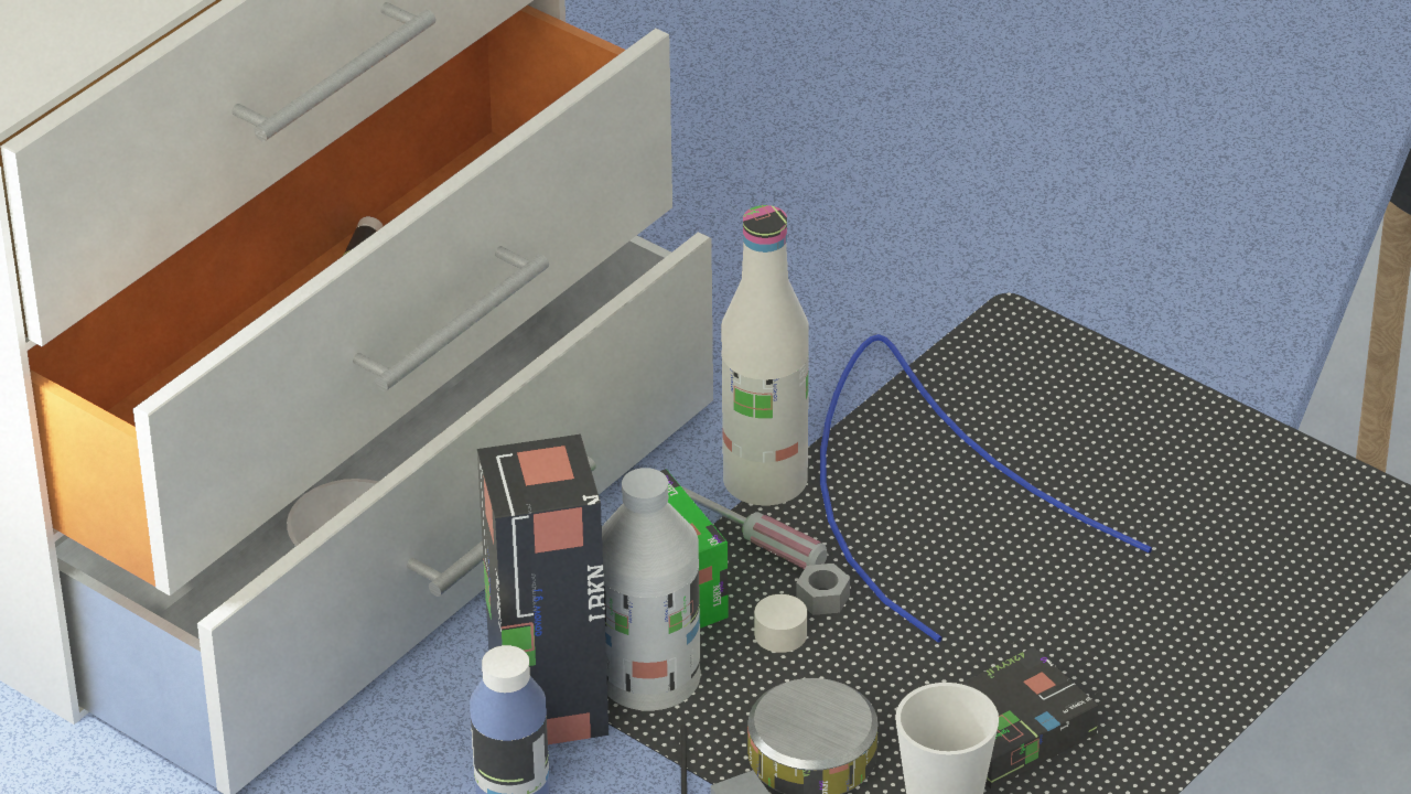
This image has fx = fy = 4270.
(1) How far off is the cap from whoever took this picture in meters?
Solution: 2.88 m
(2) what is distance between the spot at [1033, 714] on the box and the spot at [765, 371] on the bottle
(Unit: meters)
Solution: 0.31 m
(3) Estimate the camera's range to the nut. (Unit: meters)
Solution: 2.93 m
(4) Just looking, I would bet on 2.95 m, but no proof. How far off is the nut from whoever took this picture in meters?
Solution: 2.93 m
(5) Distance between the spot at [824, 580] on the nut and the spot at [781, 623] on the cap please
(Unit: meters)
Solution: 0.07 m
